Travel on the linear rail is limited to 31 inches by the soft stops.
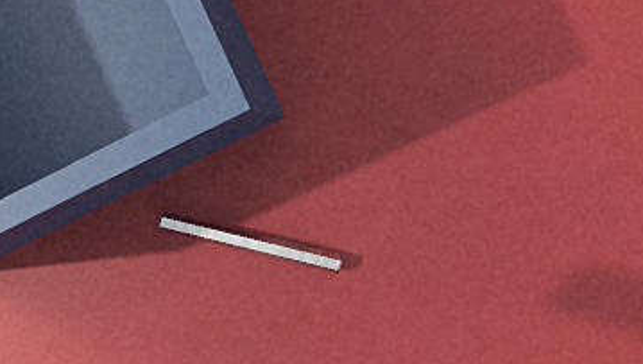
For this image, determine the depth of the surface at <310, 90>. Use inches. 7.6
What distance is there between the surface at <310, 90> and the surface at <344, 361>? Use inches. 2.2
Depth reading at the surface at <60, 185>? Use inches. 6.1
